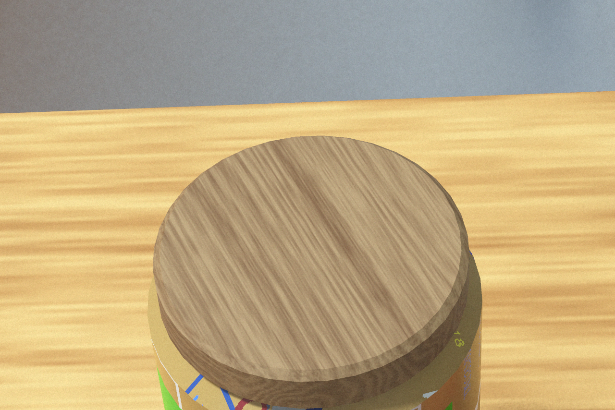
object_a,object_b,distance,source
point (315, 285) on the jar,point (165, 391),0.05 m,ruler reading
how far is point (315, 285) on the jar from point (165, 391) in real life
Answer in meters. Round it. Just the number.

0.05

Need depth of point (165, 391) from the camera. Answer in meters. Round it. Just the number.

0.48

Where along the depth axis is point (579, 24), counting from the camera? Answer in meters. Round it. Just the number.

1.97

